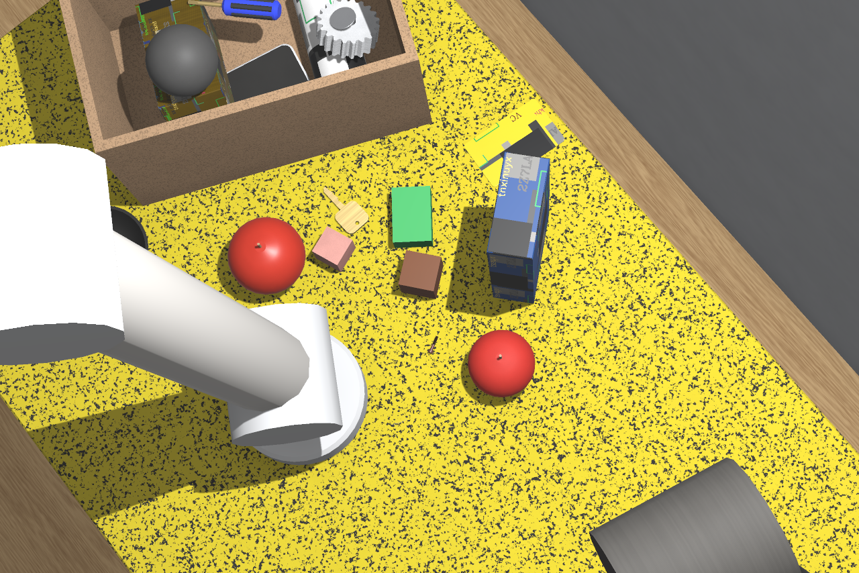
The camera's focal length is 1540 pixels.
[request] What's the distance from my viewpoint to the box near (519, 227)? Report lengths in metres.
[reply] about 1.32m
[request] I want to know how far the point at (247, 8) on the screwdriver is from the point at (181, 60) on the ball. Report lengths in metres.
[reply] about 0.11m
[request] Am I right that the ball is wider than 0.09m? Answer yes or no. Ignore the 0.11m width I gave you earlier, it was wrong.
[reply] no
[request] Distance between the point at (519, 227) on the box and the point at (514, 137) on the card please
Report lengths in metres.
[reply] about 0.22m
